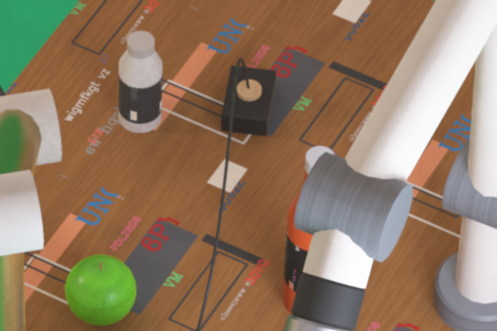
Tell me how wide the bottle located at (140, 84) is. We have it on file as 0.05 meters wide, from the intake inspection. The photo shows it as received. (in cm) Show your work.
Actual size ≈ 5.0 cm (as stated)
So the width is 5.0 cm.
